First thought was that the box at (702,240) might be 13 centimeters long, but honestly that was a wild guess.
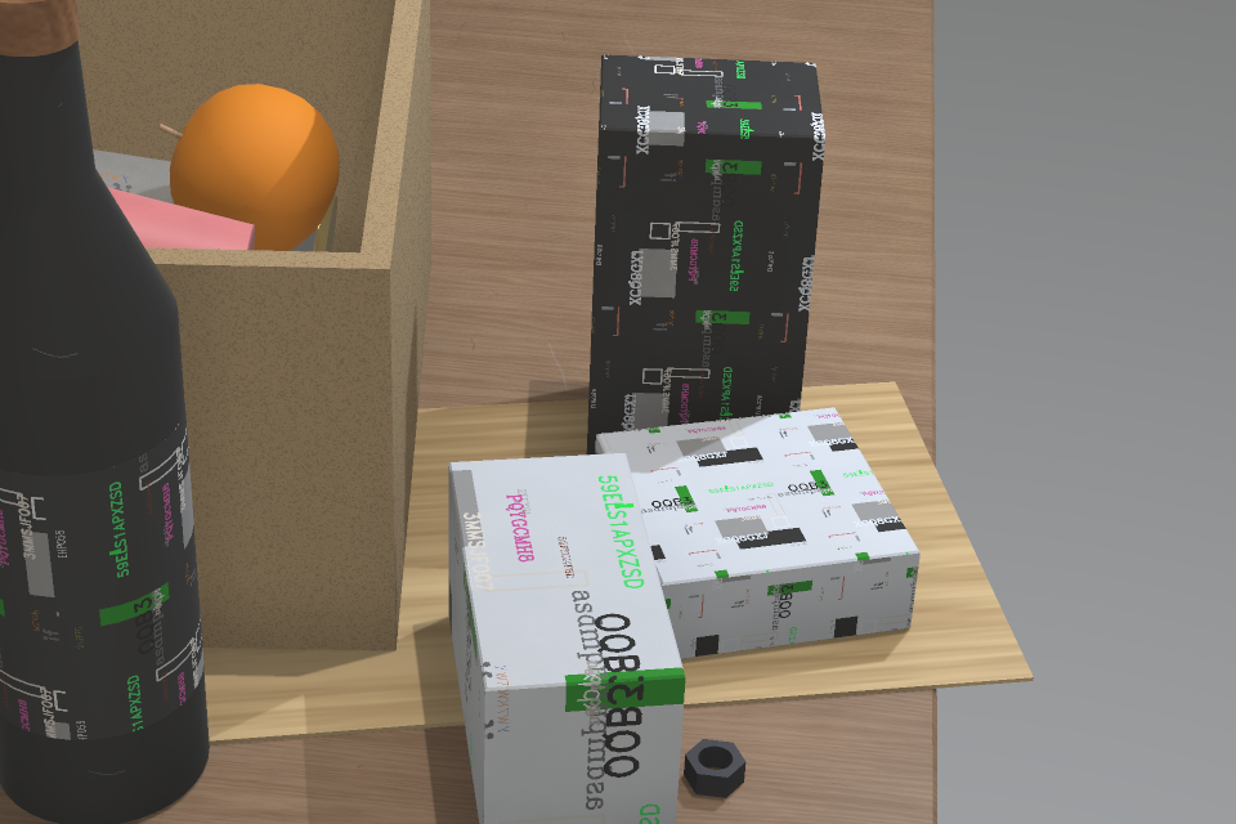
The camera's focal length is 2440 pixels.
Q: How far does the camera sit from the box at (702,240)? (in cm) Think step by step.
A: Physical size ≈ 15.1 cm
Edge pixels: (701, 421), (714, 60)
Size in the image = √((714 − 701)² + (421 − 60)²) = 361 px
Depth = focal length × physical size ÷ size in the image = 2440 × 15.1 ÷ 361 = 102.1 cm
